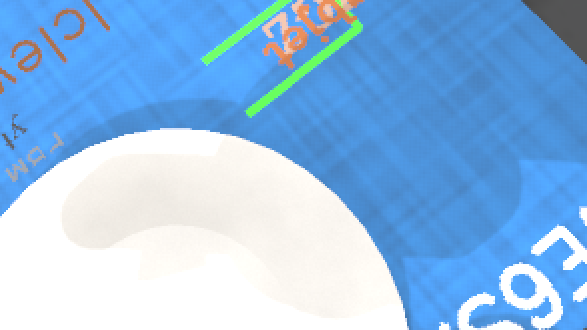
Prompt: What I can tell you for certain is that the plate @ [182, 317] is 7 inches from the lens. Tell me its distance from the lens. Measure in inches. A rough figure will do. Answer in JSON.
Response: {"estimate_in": 7}

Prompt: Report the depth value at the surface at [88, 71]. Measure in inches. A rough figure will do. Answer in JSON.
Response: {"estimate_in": 7}

